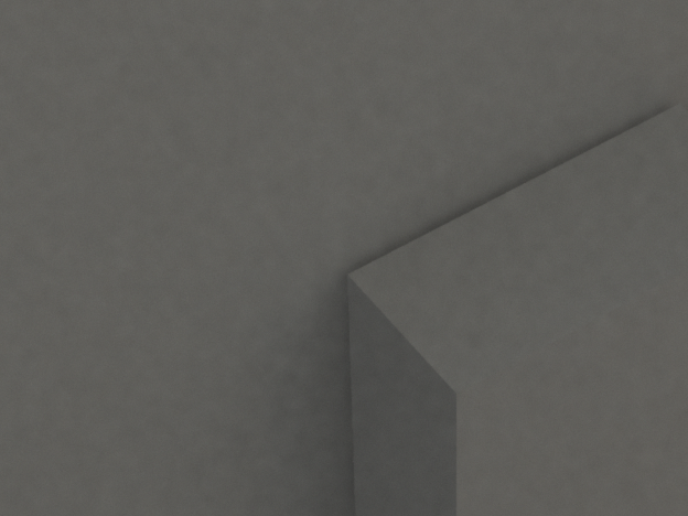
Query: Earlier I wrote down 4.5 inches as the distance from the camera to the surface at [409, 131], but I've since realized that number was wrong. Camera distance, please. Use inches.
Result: 17.8 inches
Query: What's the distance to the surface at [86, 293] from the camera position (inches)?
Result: 17.1 inches
